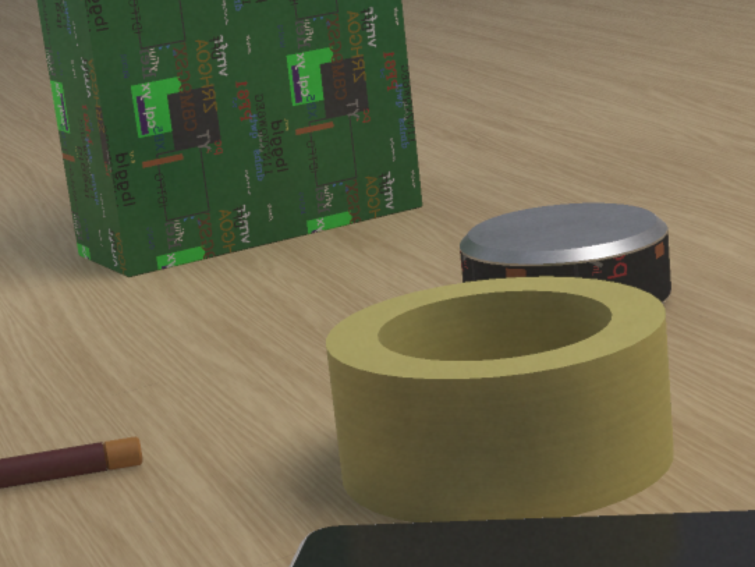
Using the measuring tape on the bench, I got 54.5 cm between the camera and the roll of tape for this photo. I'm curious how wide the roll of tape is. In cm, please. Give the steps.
Distance = 54.5 cm (given)
Edge pixels: (334, 409), (669, 389)
Size in the image = sqrt((669 - 334)^2 + (409 - 389)^2) = 336 px
Focal length: about 1940 px
True size = distance * size in the image / focal length = 54.5 * 336 / 1940 = 9.4 cm
